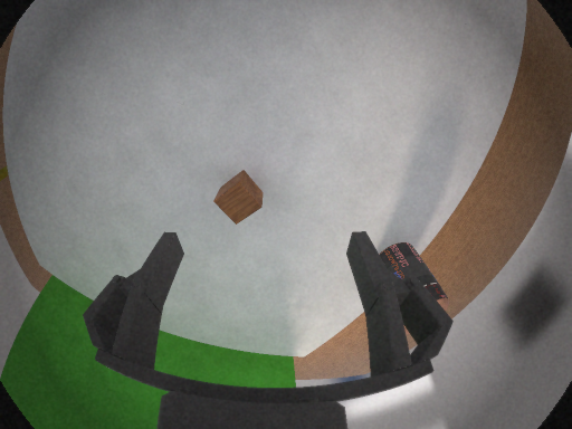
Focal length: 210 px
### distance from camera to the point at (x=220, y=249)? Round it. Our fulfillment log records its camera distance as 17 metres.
That 17 metres doesn't fit this picture. I'd estimate 0.24 metres.

